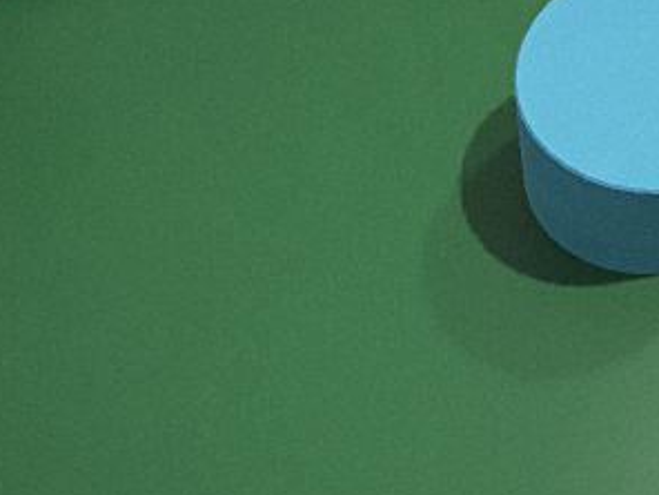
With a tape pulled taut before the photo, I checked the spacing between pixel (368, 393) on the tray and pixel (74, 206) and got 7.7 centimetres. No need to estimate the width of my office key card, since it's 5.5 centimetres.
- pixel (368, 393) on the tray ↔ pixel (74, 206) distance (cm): 7.7
